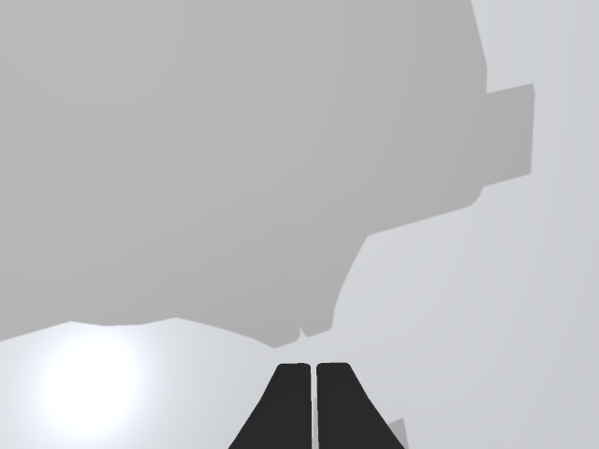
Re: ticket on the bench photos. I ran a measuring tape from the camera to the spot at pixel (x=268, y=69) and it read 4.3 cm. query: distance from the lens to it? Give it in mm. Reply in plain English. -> Seen from the camera, the spot at pixel (x=268, y=69) lies at a depth of 43 millimeters.
